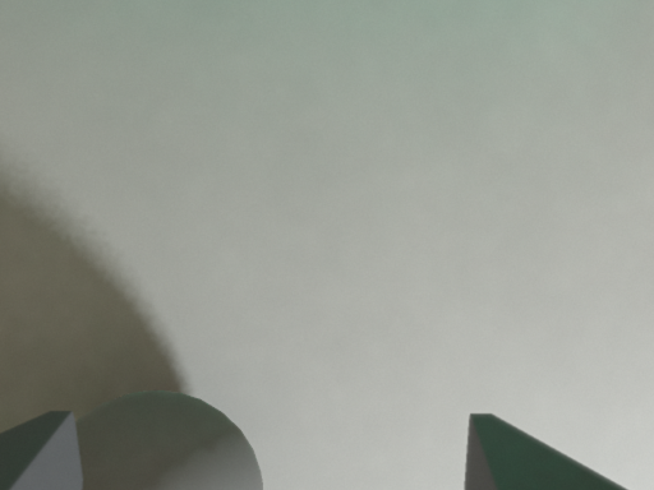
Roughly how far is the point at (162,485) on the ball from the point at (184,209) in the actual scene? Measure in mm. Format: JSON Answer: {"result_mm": 92}
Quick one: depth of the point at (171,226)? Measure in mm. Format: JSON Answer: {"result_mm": 241}
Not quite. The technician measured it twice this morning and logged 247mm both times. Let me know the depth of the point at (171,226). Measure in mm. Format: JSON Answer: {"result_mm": 247}
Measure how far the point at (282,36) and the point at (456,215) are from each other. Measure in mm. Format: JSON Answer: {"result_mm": 88}
